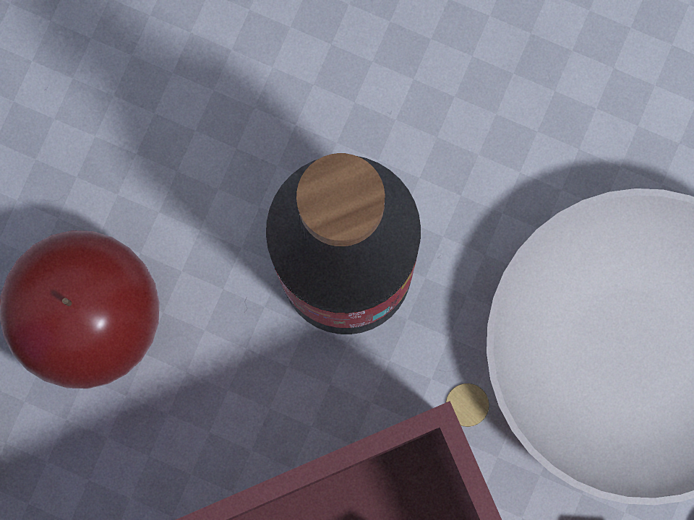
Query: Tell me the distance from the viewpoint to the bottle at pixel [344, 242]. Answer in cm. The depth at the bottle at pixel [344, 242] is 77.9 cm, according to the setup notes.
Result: 77.9
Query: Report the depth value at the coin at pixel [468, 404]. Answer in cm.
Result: 103.3
